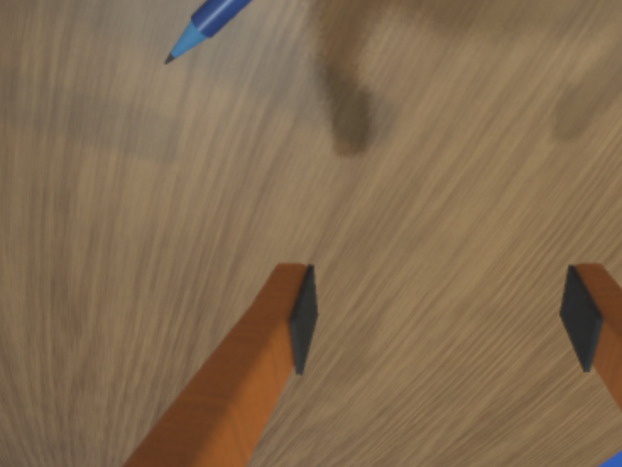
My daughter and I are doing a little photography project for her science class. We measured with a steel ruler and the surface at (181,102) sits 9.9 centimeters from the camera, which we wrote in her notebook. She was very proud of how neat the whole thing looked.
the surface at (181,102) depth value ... 9.9 centimeters
